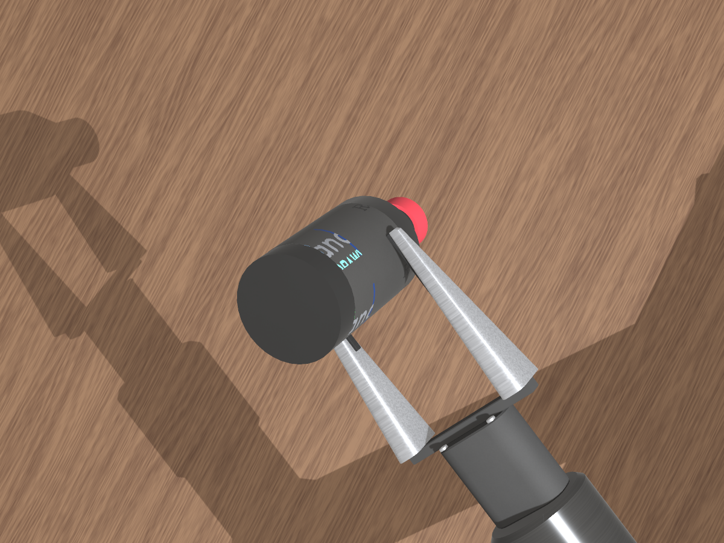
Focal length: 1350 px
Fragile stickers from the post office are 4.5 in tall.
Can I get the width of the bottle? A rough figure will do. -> about 2 in
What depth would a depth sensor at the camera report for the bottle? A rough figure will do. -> about 25 in
